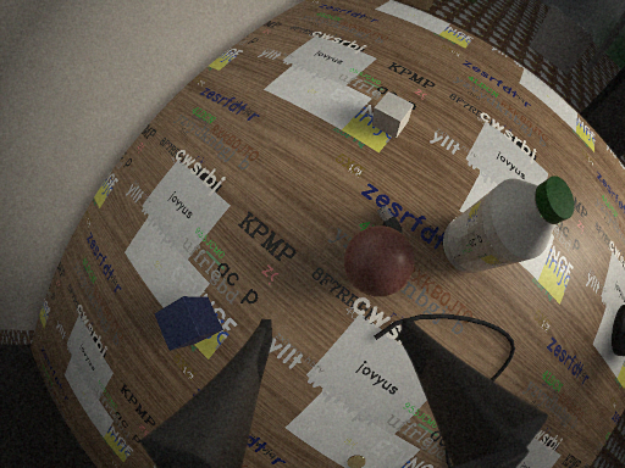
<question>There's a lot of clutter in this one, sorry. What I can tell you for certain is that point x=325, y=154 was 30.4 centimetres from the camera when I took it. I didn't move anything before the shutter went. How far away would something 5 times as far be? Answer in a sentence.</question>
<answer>That would be 152 centimetres.</answer>
